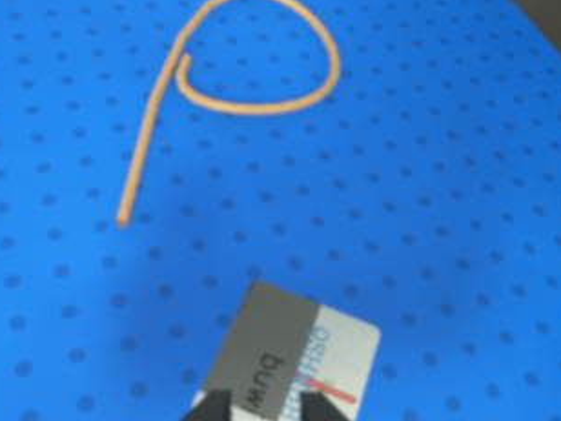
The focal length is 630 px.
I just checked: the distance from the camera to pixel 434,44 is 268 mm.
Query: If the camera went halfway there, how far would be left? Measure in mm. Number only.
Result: 134
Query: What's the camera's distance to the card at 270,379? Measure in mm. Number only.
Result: 162
